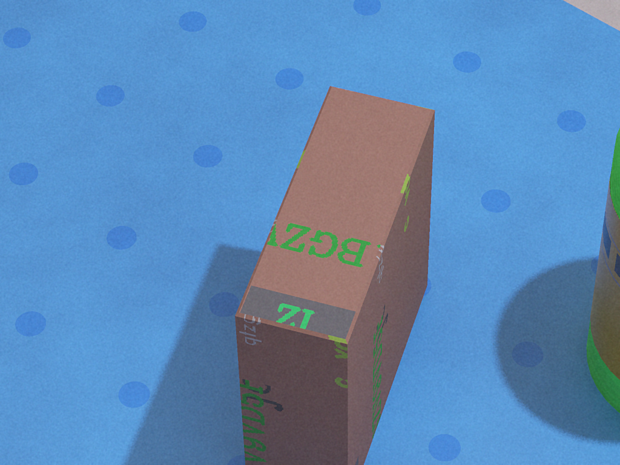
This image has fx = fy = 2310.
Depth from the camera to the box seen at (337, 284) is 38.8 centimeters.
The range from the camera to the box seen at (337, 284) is 38.8 centimeters.
